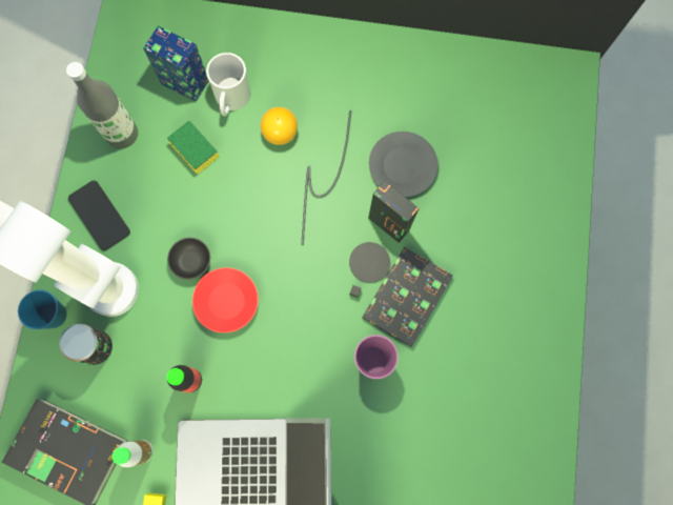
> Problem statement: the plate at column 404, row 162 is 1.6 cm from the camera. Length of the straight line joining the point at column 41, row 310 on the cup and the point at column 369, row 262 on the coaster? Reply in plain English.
Roughly 0.7 m.
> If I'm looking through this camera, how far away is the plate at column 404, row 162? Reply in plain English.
Roughly 1.6 m. The 1.6 cm figure must have the wrong number or unit.
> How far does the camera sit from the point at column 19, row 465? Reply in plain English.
Somewhere near 1.4 m.
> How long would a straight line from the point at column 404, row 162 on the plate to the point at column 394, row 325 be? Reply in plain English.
0.4 m
